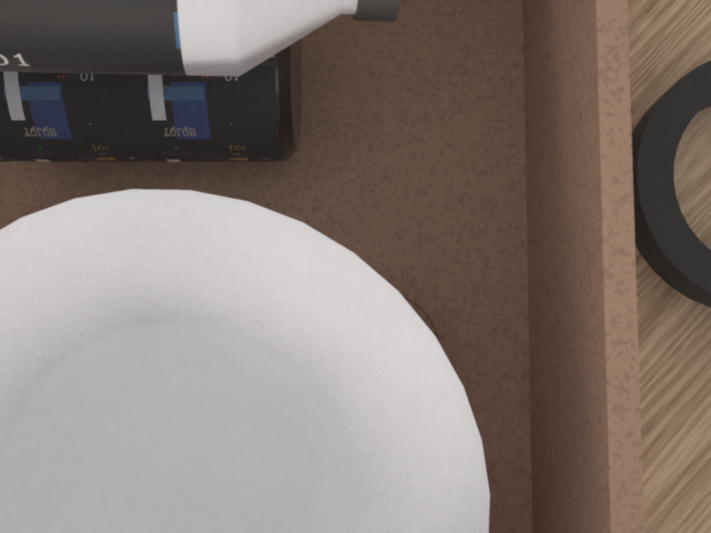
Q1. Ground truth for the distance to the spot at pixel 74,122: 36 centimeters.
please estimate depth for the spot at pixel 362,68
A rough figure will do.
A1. 42 centimeters

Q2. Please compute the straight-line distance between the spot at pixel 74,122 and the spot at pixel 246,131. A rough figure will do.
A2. 7 centimeters

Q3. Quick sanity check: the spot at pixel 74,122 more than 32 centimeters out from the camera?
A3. Yes

